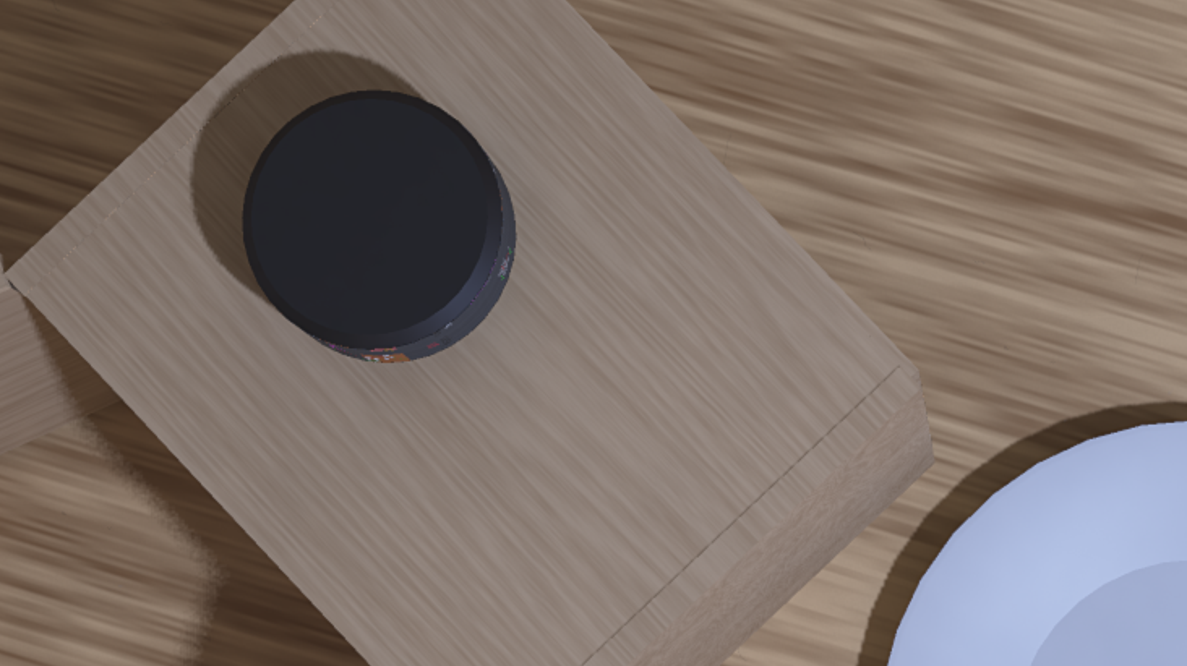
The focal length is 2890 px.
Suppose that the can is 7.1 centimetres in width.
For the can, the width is 7.1 centimetres.
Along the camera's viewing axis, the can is 74.9 centimetres out.
